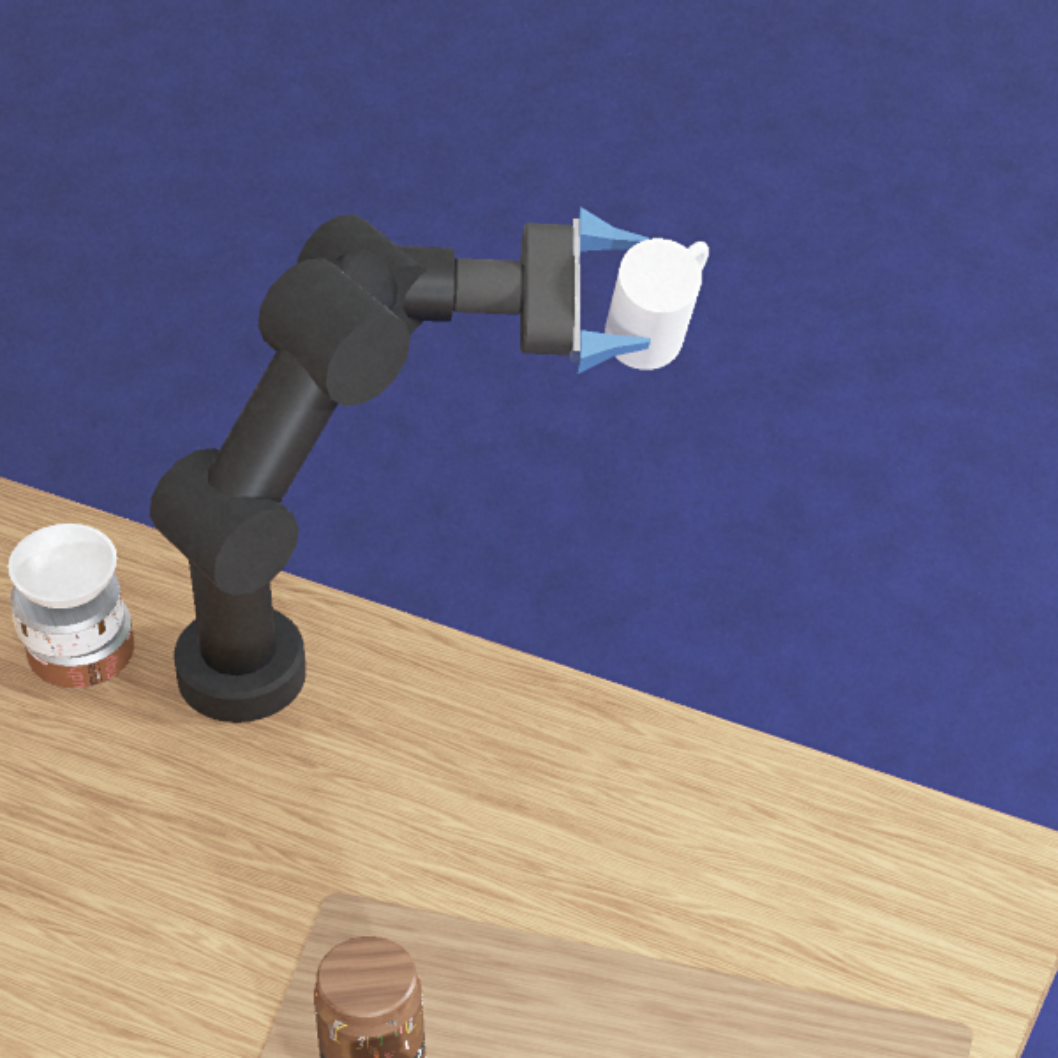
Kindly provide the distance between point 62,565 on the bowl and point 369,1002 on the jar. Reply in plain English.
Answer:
0.55 m or so.
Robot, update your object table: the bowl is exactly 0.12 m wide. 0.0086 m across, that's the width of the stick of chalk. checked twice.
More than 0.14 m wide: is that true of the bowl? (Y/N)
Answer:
N
